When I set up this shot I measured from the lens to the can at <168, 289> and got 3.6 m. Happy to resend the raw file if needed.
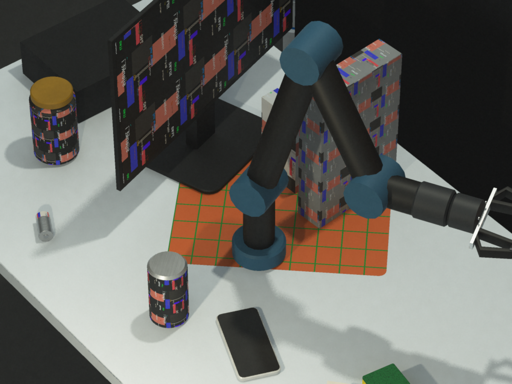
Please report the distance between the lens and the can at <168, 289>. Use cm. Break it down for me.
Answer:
Depth ≈ 360.0 cm, as given
So the depth is 360.0 cm.
